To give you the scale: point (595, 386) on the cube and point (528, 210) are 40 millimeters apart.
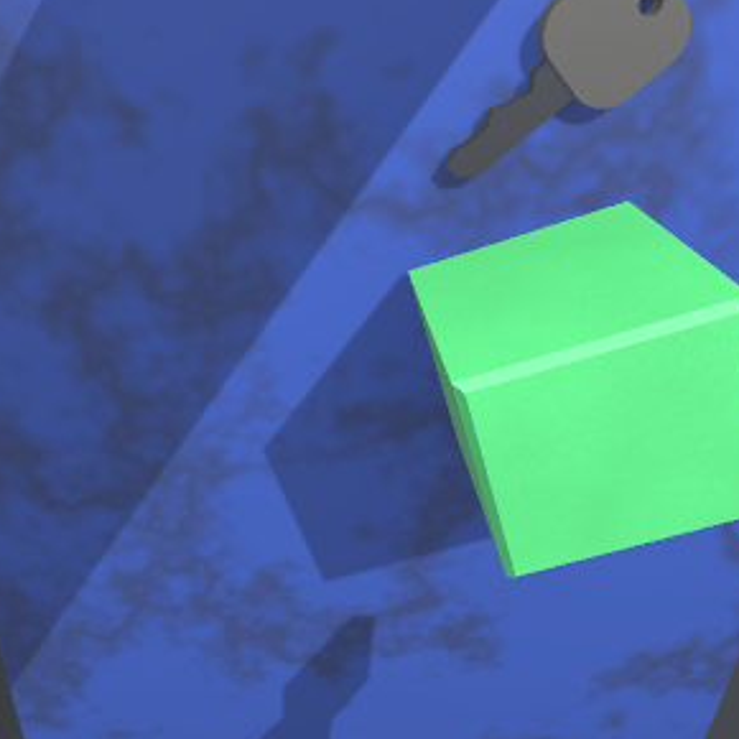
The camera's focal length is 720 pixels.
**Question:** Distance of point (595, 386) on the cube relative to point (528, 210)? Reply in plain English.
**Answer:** 40 millimeters, as you mentioned.

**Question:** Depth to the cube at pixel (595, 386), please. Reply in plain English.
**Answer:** The camera is 98 millimeters from the cube at pixel (595, 386).

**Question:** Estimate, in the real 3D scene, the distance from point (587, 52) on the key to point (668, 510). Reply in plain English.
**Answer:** I get 69 millimeters.

